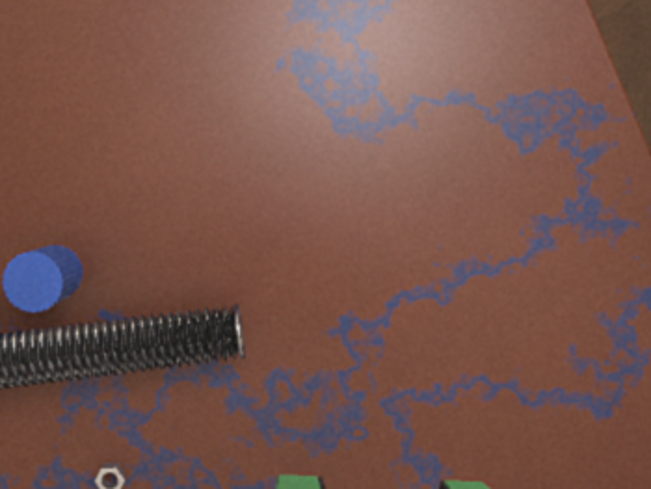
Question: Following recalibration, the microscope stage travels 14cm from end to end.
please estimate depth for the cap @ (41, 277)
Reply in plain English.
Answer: 21.2cm, roughly.

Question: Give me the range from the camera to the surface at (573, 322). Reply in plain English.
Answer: Looks like 25.9cm.

